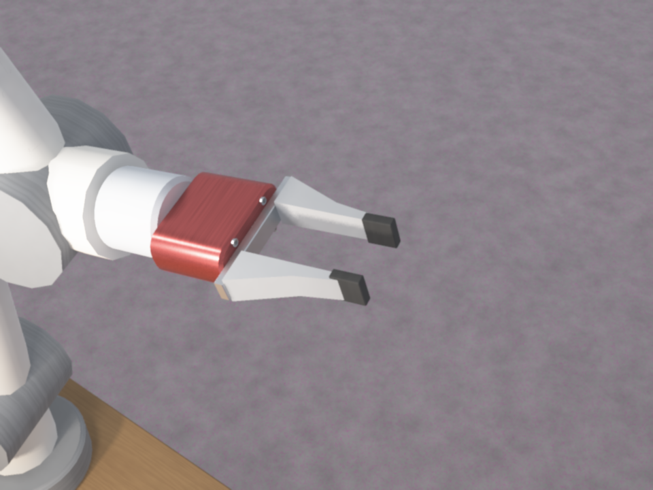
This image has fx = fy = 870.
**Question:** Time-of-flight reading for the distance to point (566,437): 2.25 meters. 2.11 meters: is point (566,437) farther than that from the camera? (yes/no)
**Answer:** Yes.

